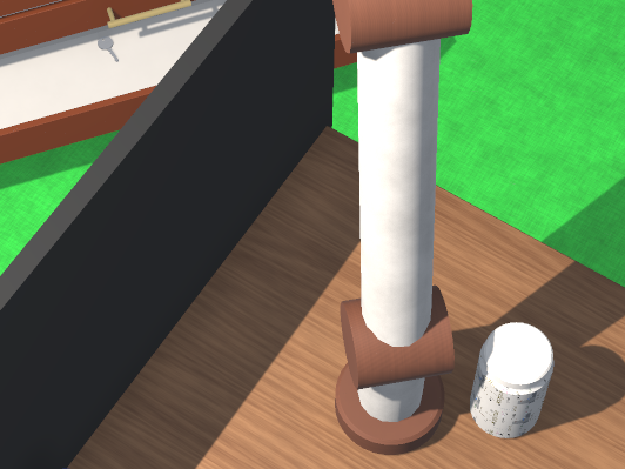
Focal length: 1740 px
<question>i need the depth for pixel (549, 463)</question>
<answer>~180 cm</answer>
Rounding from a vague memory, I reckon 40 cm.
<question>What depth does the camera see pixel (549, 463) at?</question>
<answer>~180 cm</answer>
